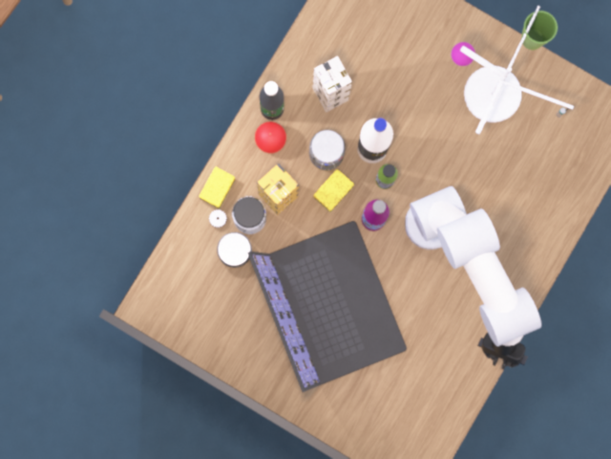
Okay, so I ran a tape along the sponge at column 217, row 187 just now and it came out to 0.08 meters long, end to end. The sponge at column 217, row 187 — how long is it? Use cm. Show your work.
True span = 8.0 cm (your figure)
So the length is 8.0 cm.
